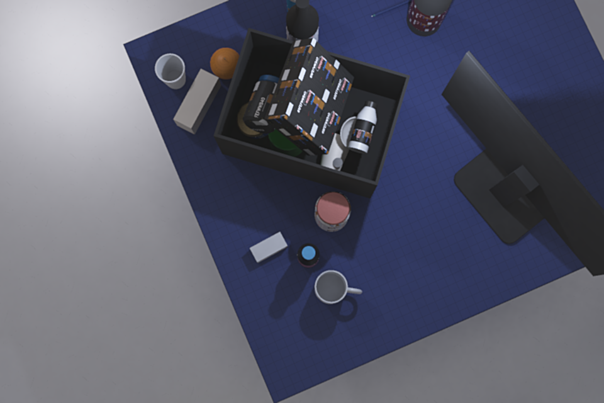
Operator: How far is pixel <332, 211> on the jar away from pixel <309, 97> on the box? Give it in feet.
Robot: Approximately 0.9 feet.
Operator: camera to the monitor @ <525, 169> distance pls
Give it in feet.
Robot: I'd say 6.5 feet.
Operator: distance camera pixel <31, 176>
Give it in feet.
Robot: About 9.8 feet from the camera.
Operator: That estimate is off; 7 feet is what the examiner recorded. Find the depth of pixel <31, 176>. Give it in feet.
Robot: I'll go with the given 7 feet.
